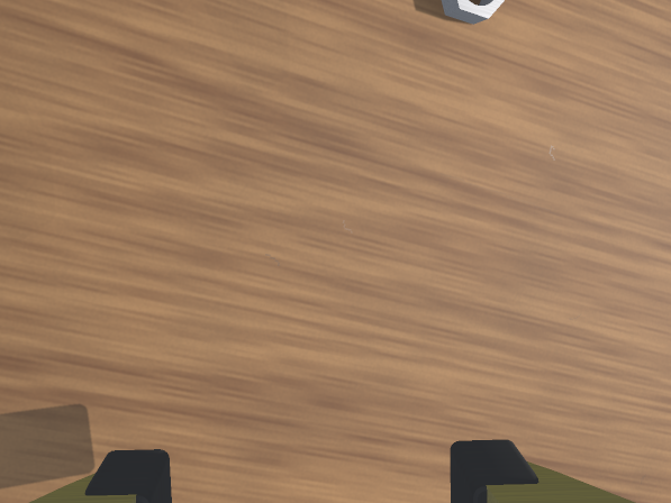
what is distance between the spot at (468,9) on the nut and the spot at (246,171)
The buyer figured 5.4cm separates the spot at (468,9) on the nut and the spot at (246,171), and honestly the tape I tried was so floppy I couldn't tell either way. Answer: 6cm
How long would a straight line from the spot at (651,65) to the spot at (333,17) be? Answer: 8.4cm
